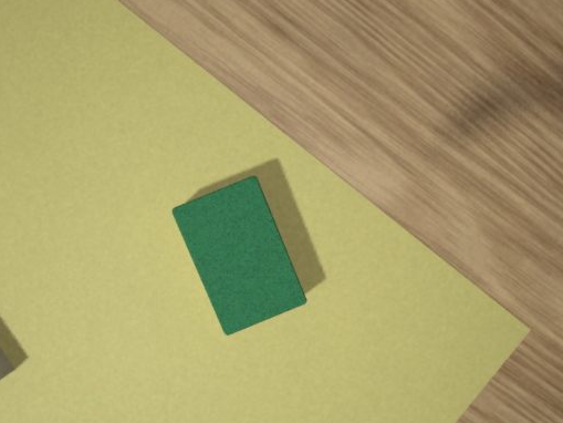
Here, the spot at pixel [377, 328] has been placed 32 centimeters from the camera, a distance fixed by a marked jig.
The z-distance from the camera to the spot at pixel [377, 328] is 32 centimeters.
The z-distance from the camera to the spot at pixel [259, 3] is 31.2 centimeters.
